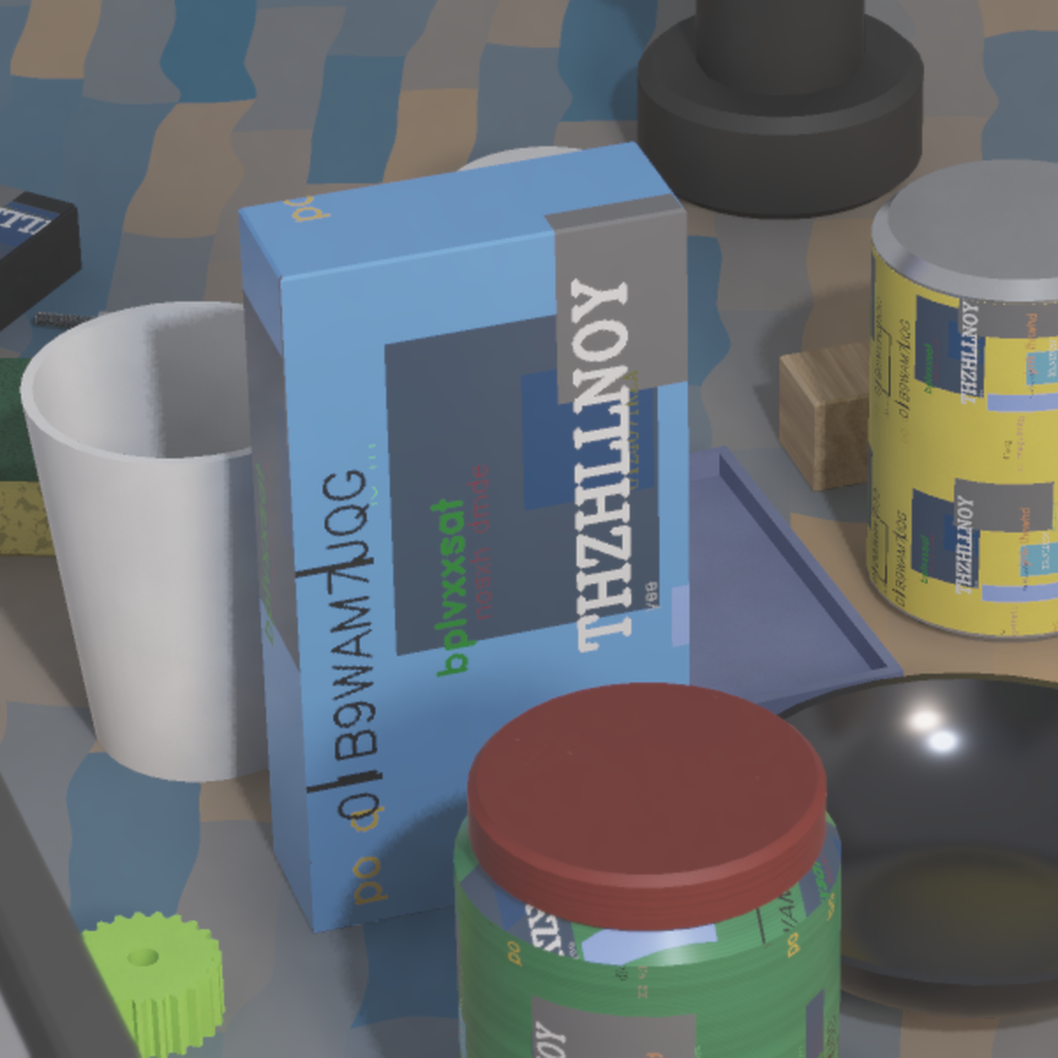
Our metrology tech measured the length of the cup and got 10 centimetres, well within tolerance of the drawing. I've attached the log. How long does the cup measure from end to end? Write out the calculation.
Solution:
Real span ≈ 10.0 cm (given)
So the length is 10.0 cm.
